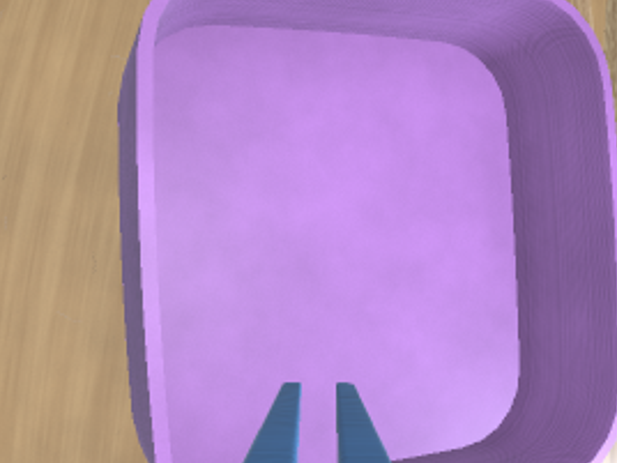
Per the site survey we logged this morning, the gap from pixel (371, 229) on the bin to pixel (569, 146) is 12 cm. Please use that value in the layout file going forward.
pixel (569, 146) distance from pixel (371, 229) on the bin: 12 cm
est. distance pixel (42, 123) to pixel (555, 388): 32 cm
